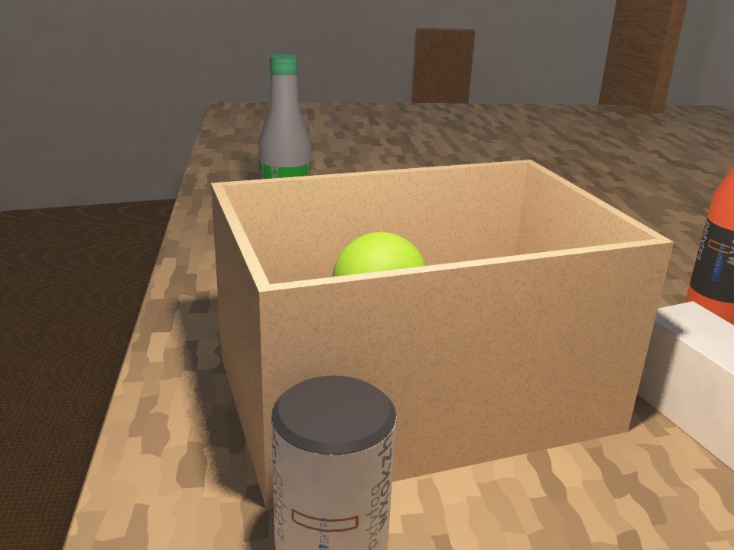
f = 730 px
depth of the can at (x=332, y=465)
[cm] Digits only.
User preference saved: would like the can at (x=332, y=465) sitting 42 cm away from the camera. 40.5
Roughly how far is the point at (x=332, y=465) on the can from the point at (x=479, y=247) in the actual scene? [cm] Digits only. 35.3
